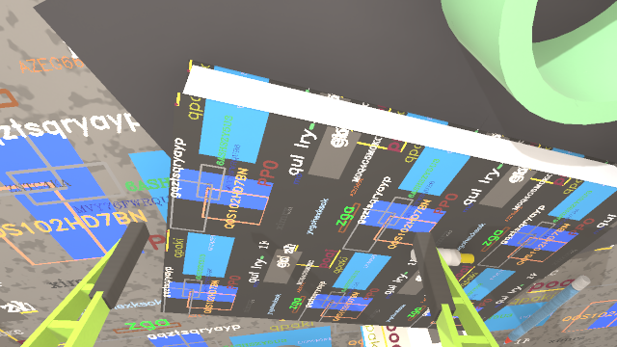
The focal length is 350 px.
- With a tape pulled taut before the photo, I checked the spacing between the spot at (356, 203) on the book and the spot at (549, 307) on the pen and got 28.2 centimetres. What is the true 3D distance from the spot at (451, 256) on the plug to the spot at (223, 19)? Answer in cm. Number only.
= 17.2
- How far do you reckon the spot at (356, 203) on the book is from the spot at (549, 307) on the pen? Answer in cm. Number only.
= 28.2
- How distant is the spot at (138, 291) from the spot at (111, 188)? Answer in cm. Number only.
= 11.2
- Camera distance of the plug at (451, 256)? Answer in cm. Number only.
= 20.3
